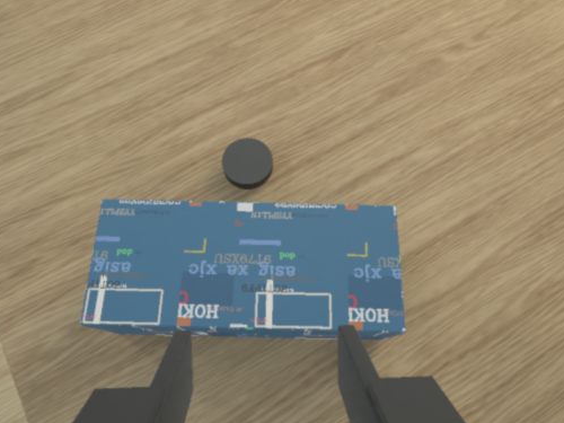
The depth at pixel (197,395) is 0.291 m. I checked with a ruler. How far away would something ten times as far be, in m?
That comes to 2.91 m.
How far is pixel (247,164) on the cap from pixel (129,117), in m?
0.107 m
